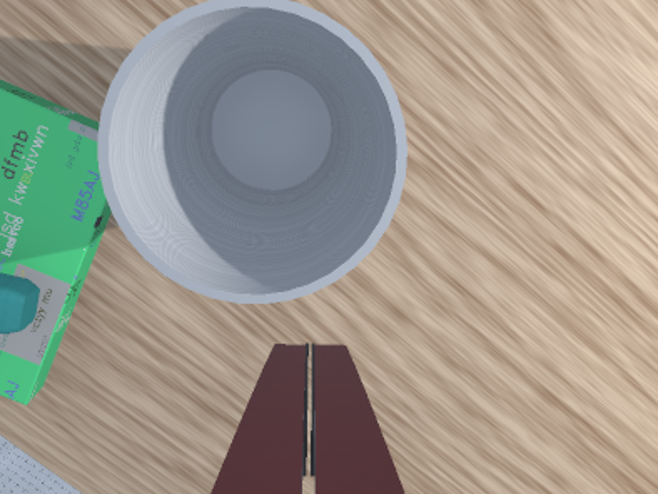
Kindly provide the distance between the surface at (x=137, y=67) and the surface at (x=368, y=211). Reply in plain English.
Roughly 79 millimetres in a straight line.
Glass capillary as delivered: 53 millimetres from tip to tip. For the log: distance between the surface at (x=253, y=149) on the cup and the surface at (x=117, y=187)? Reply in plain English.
Around 109 millimetres, point to point.
